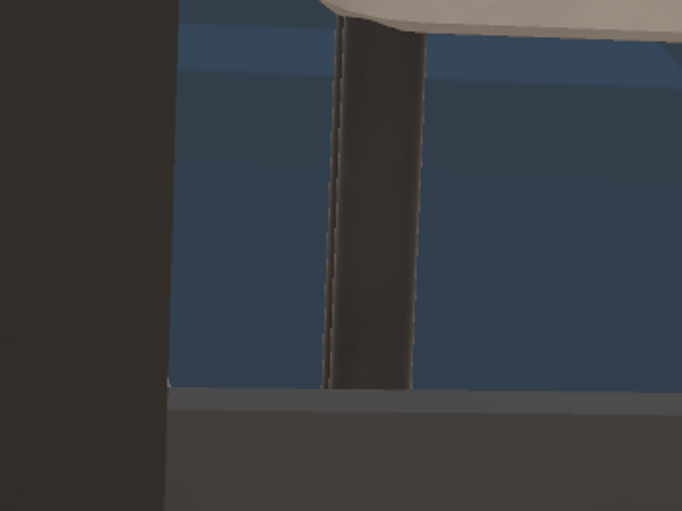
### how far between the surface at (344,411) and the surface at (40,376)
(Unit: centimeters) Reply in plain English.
As the crow flies, the surface at (344,411) to the surface at (40,376) is 45.9 centimeters.

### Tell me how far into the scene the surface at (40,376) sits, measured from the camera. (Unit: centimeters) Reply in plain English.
The distance between the lens and the surface at (40,376) is 48.7 centimeters.

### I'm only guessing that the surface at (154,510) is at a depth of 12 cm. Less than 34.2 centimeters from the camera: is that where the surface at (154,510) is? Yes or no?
No.

